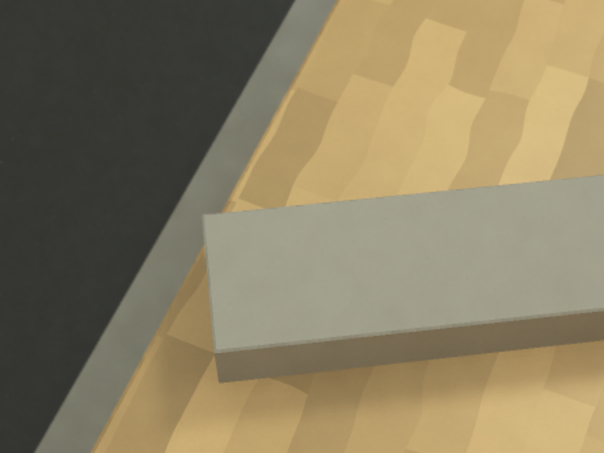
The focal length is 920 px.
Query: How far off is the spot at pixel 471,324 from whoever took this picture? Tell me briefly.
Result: Close to 33.8 cm.
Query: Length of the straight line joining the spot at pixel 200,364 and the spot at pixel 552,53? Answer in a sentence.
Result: I'd say 22.7 cm.
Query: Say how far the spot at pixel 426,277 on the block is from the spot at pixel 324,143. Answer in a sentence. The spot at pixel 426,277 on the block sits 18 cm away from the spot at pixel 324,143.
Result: It's 18 cm, as stated.
